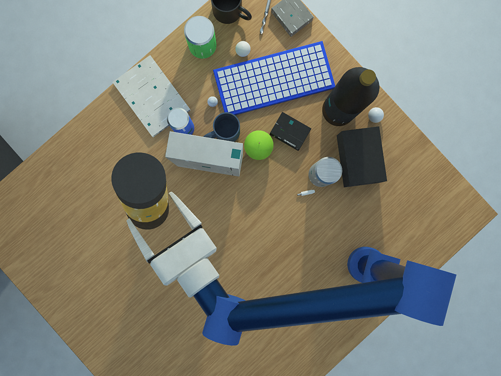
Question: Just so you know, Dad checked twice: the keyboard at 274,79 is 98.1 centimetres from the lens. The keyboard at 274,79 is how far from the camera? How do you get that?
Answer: Depth: about 98.1 cm (as stated)
So the depth is 98.1 cm.
